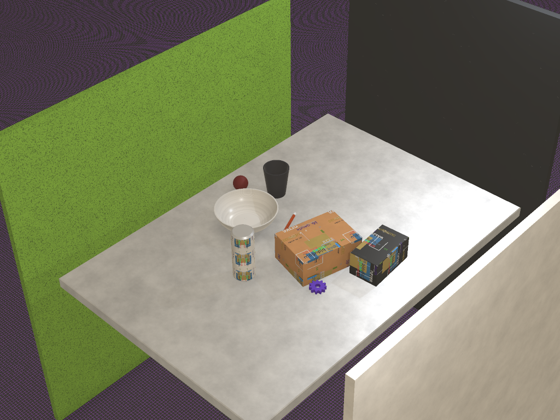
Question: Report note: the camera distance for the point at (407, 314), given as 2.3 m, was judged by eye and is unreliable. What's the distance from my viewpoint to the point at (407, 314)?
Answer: Looks like 2.99 m.

